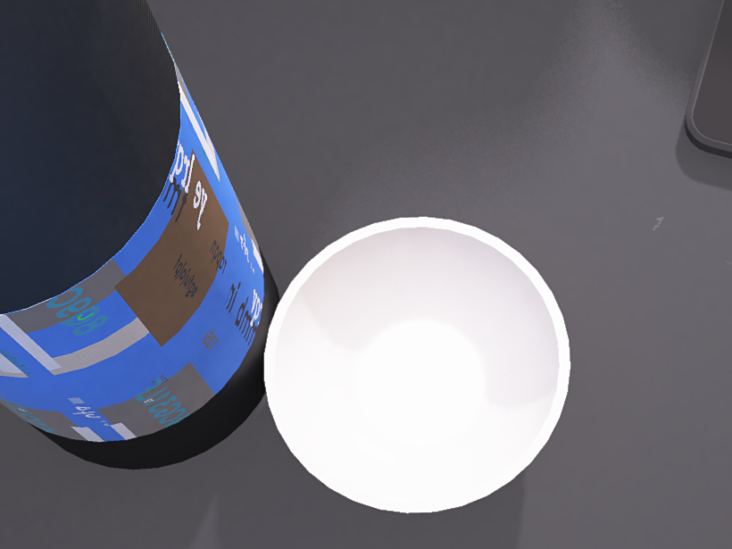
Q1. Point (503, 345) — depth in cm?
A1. Estimated at 45 cm.

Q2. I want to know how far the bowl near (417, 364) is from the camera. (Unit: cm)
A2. I'd say 45 cm.

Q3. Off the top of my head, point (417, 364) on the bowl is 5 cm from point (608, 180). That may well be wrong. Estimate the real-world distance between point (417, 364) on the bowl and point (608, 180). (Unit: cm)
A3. Around 9 cm, point to point.

